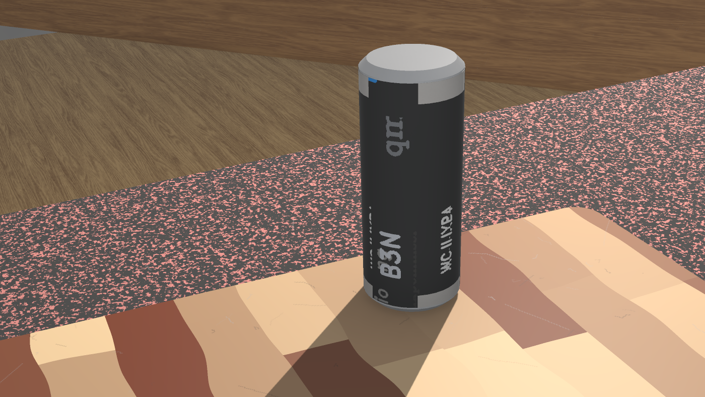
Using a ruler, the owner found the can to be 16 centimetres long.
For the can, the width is 5.9 centimetres.
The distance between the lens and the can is 54.9 centimetres.
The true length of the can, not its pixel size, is 16 centimetres.
